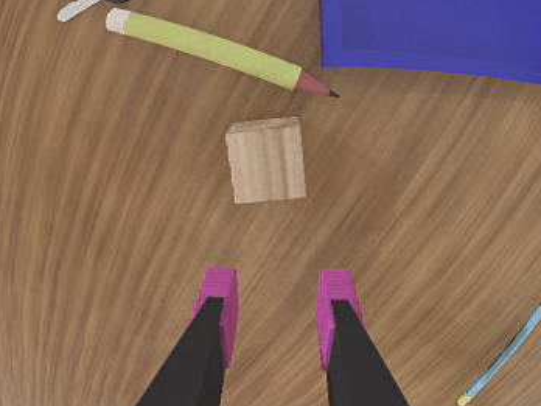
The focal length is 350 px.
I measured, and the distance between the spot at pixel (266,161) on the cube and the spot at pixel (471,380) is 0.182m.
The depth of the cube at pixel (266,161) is 0.096m.
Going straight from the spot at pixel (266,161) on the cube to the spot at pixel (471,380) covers 0.182m.
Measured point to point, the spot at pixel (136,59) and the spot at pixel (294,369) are 0.152m apart.
